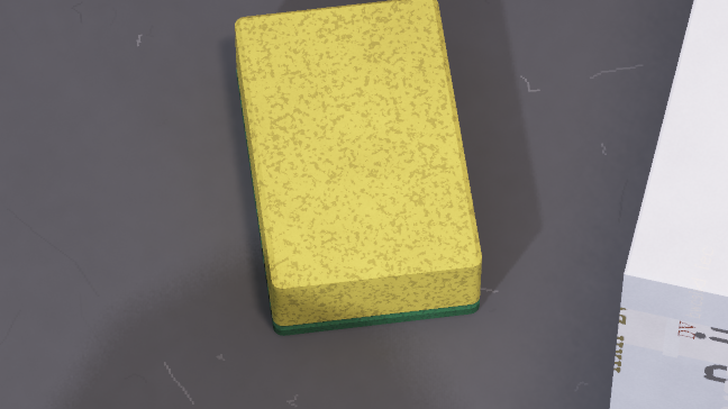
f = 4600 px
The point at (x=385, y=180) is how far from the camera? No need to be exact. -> Estimated at 162 cm.
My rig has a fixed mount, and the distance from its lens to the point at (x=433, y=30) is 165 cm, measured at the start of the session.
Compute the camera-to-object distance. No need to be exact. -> Based on your figure, 165 cm.
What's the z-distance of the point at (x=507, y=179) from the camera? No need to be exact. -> The camera is 166 cm from the point at (x=507, y=179).
